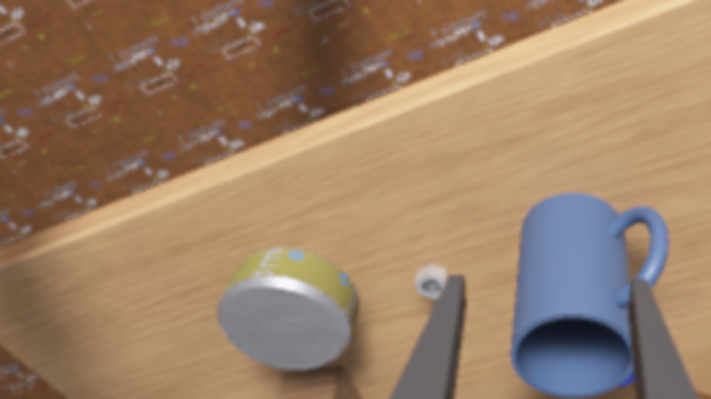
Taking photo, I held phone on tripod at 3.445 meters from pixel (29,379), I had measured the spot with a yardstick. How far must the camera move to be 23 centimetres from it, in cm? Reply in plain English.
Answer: That comes to 321.5 centimetres.
